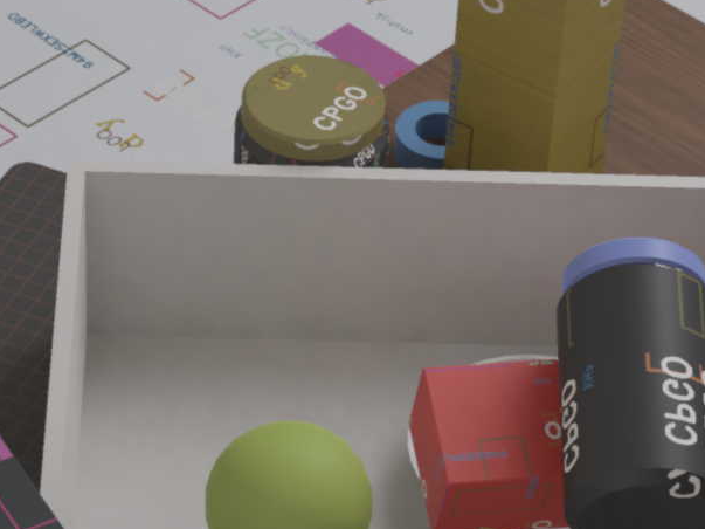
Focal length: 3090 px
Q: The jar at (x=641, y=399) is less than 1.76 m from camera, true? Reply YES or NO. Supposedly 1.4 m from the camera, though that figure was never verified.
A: YES.
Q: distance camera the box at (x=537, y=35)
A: Approximately 1.69 m.
